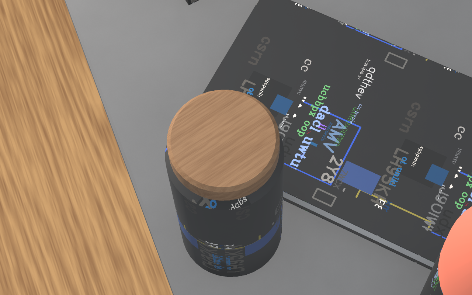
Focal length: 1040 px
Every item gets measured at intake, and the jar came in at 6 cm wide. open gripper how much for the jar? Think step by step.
Actual size = 6.0 cm, as given
No estimate is needed, so the answer is 6.0 cm.
